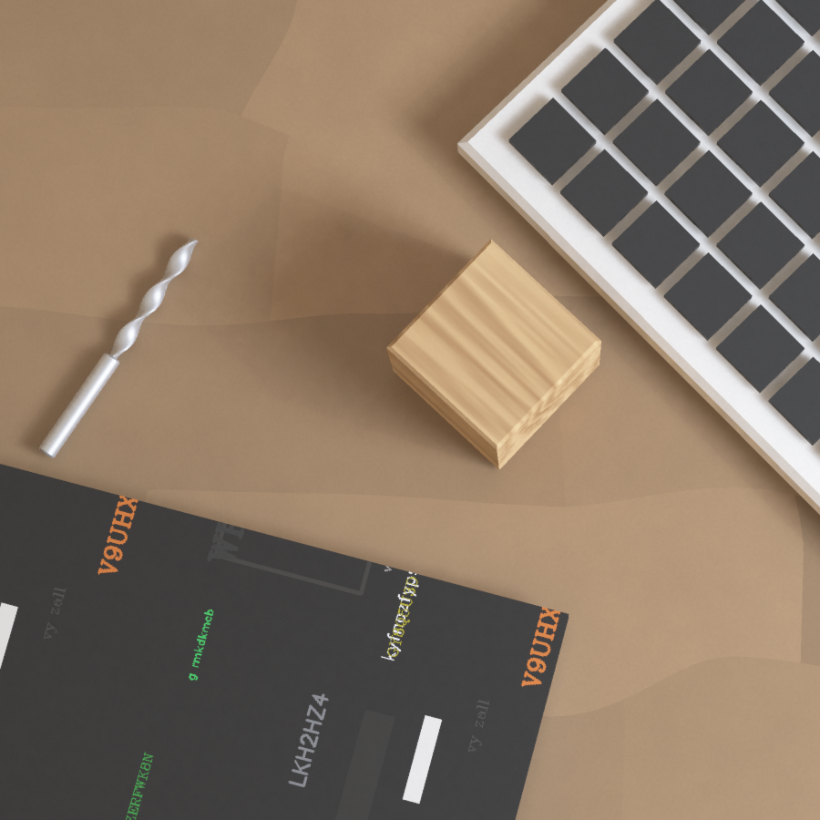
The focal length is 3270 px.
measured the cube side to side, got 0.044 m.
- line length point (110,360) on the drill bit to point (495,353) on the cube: 0.106 m
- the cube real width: 0.044 m
